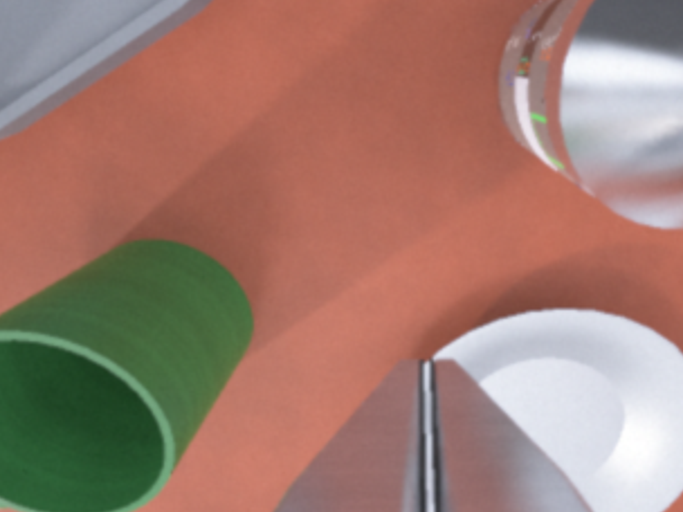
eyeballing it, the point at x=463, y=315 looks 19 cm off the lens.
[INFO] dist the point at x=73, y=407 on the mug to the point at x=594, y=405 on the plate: 25 cm.
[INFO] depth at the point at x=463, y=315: 22 cm.
